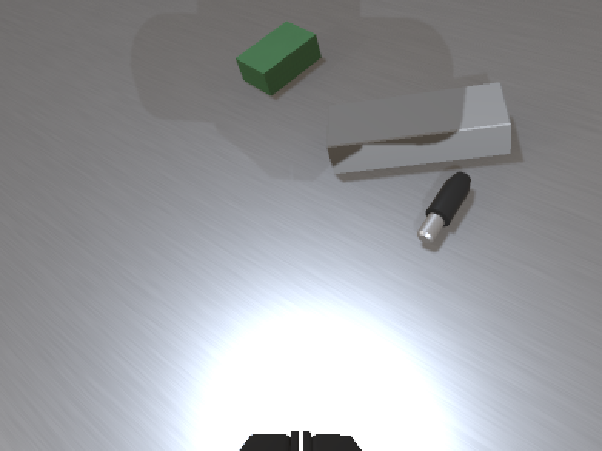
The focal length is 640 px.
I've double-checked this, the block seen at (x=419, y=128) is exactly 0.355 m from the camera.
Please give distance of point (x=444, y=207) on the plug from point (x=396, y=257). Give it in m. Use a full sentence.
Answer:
As the crow flies, point (x=444, y=207) on the plug to point (x=396, y=257) is 0.036 m.
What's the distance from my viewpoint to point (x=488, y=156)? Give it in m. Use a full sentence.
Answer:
Along the camera's viewing axis, point (x=488, y=156) is 0.362 m out.
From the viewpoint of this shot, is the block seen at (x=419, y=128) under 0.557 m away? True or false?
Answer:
true
